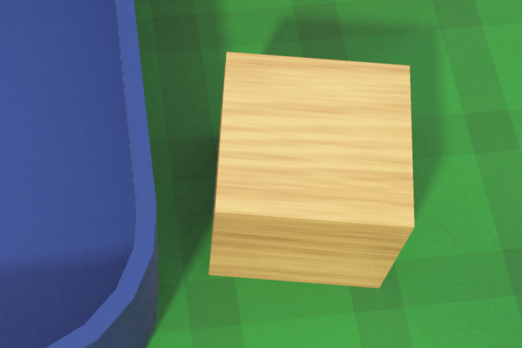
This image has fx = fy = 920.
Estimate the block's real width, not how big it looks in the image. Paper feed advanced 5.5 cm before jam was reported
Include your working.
Distance ≈ 22.2 cm
Opposite edges: (216, 163), (412, 178)
Apparent size = √((412 - 216)² + (178 - 163)²) = 197 px
Physical size = distance · apparent size / focal length = 22.2 · 197 / 920 = 4.8 cm
